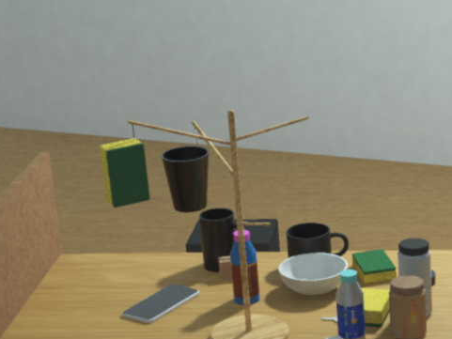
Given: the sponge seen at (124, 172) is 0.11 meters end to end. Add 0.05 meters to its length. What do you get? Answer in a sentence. Going by the figure you gave, it's 0.16 meters.
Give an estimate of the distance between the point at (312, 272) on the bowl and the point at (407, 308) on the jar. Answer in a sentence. It comes to 0.36 meters.
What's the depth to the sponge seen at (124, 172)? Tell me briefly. 2.31 meters from the camera.
